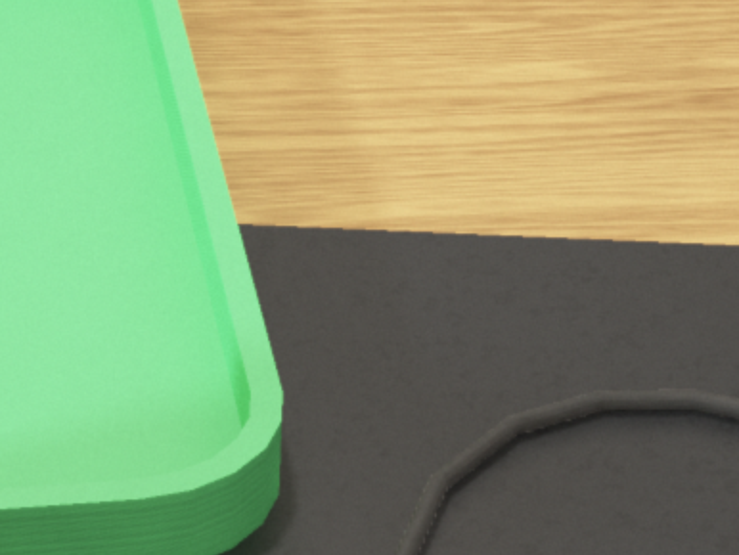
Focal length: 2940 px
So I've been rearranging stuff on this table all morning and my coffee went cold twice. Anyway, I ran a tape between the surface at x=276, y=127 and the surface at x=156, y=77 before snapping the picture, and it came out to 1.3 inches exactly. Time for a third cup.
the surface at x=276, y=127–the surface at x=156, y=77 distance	1.3 inches
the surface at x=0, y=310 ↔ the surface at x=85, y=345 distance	0.9 inches
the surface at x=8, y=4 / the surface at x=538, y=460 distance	8.6 inches
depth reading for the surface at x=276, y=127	27.5 inches
